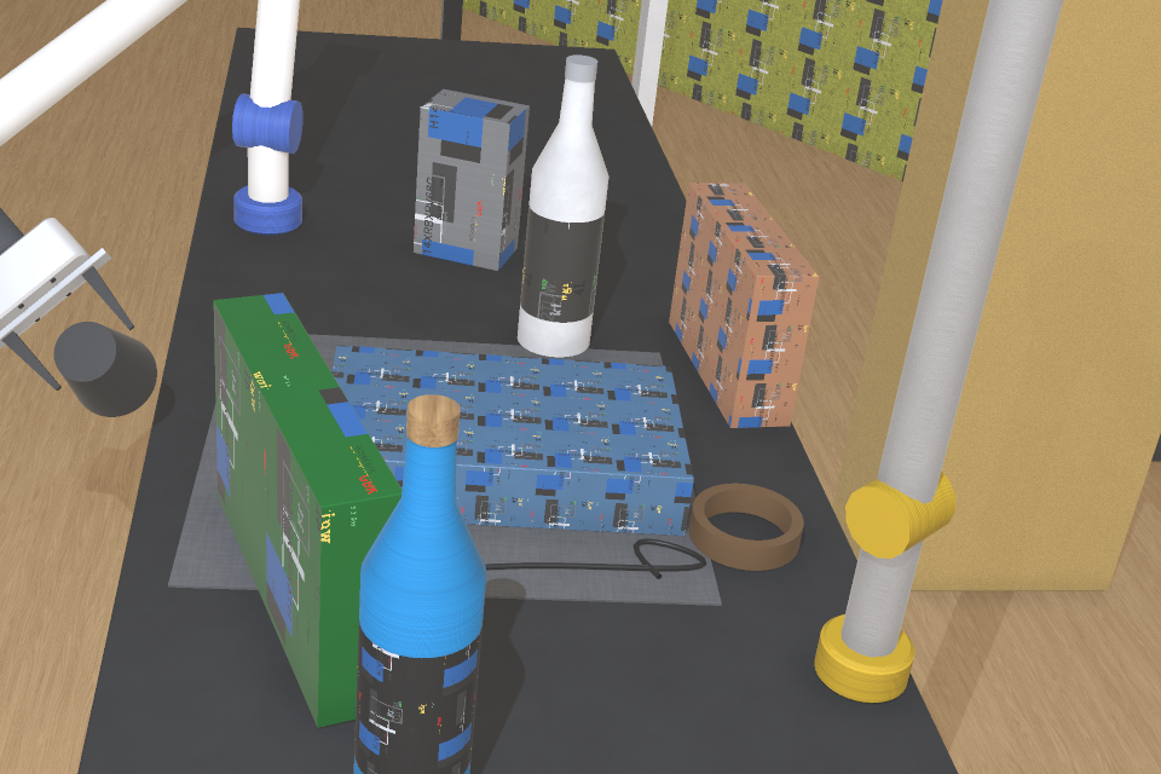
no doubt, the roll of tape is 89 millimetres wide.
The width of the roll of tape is 89 millimetres.
